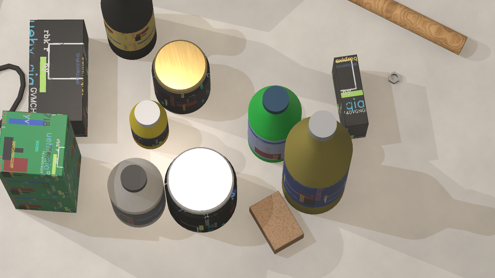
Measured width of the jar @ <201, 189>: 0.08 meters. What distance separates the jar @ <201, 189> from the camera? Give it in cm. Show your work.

Actual size ≈ 8.0 cm (given)
Edges: (165, 189), (236, 189)
Apparent size = 236 - 165 = 71 px
Focal length ≈ 2130 px
Depth = focal length · actual size / apparent size = 2130 · 8.0 / 71 = 240.0 cm
